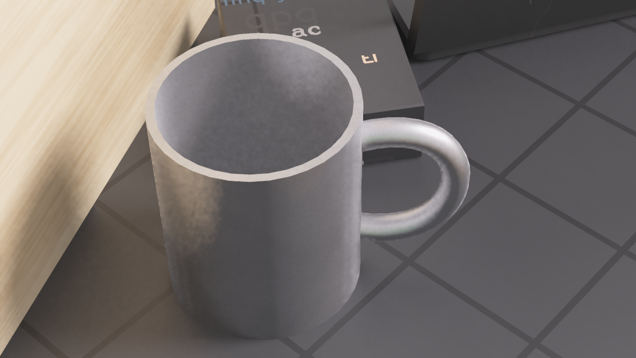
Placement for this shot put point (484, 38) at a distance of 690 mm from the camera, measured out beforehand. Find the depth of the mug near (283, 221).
Approximately 507 mm
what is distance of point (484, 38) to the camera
690 mm
